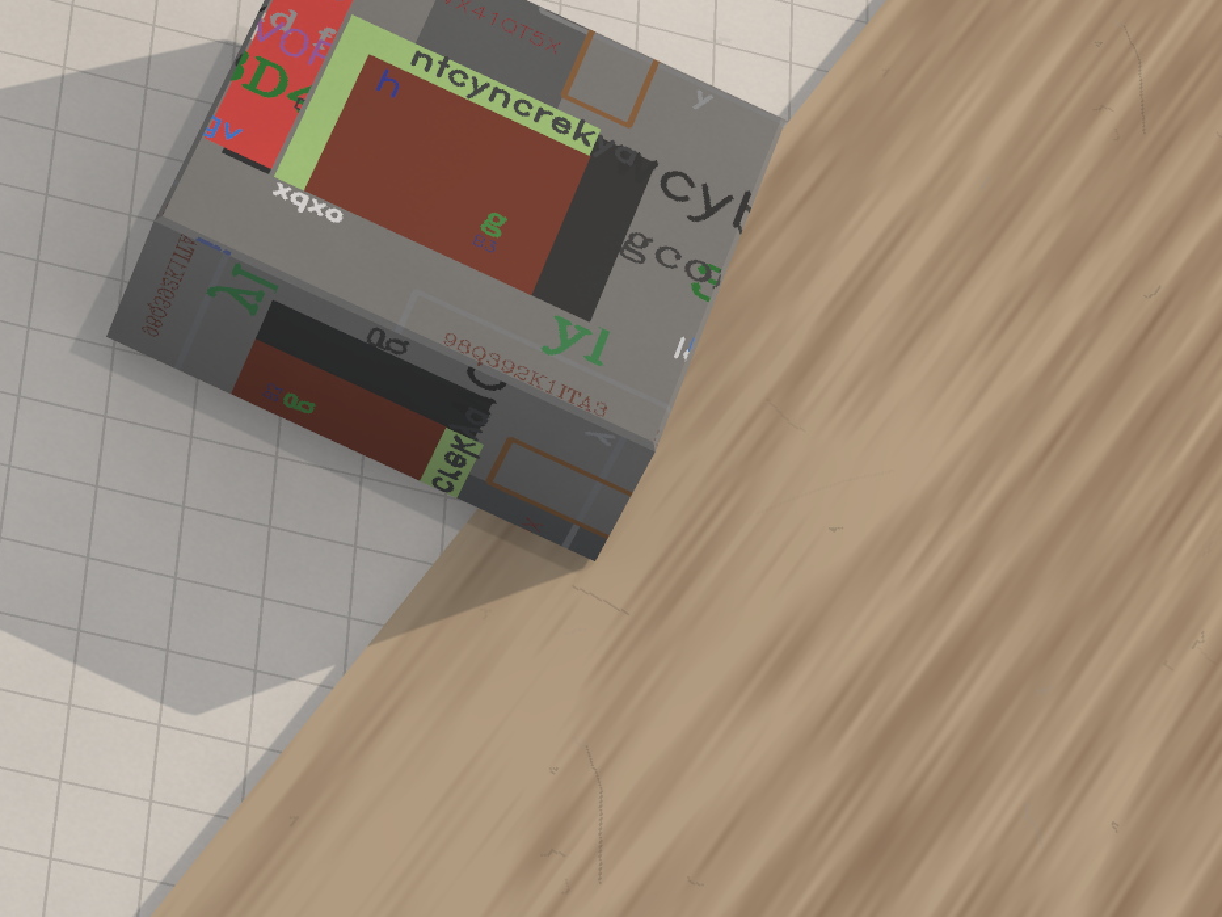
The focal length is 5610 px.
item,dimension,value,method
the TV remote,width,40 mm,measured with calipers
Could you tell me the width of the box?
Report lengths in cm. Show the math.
Depth ≈ 80.6 cm
Edges: (206, 117), (696, 344)
Size in pixels = √((696 - 206)² + (344 - 117)²) = 540 px
Real size = depth × size in pixels / focal length = 80.6 × 540 / 5610 = 7.8 cm
